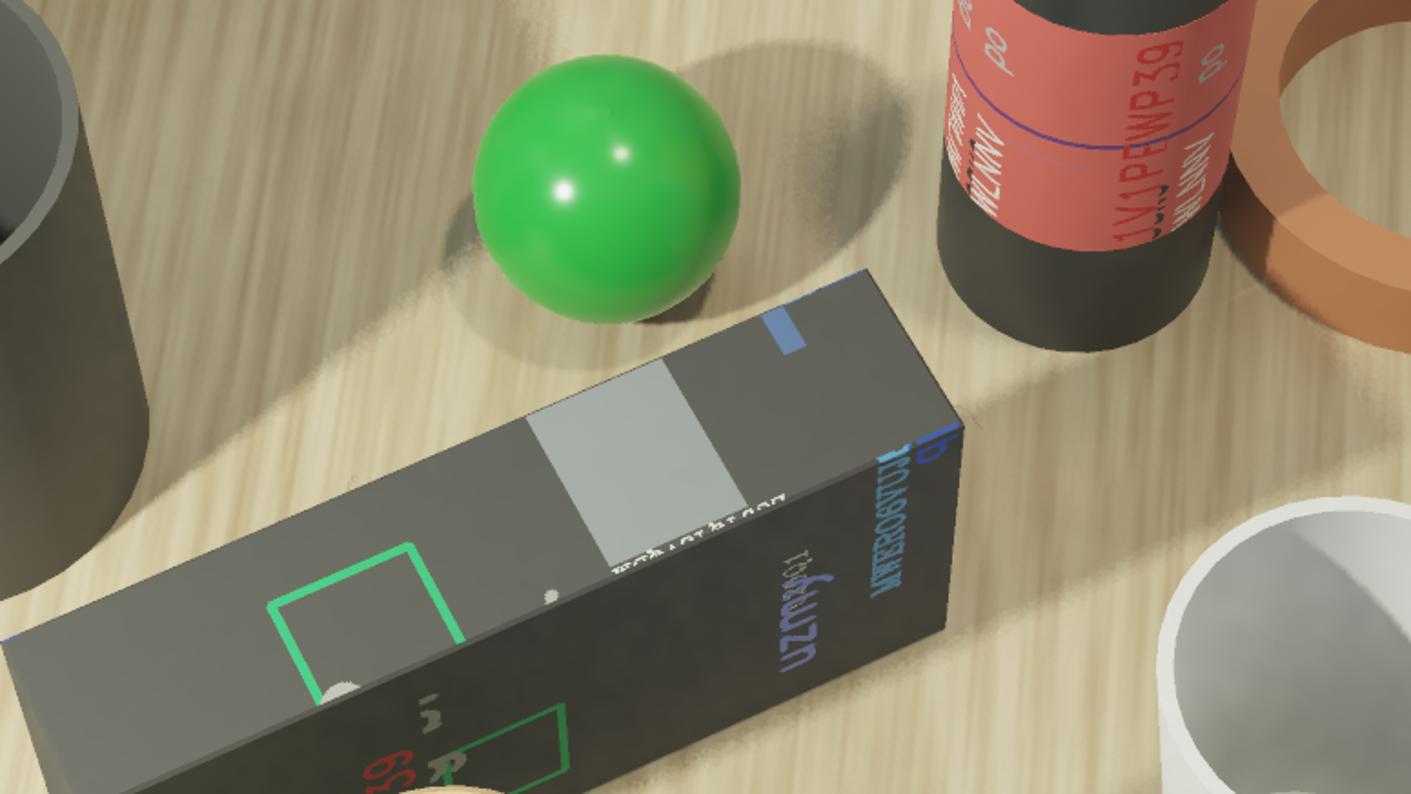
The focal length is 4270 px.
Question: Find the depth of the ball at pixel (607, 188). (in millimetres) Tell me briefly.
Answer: Roughly 874 mm from the viewpoint.

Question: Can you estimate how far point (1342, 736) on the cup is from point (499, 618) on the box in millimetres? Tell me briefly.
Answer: 174 mm or so.

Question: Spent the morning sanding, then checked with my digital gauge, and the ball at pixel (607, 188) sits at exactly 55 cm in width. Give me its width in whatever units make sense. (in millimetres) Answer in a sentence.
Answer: Roughly 55 mm. The 55 cm figure must have the wrong number or unit.

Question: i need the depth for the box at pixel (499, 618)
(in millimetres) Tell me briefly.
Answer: 790 mm from the camera.

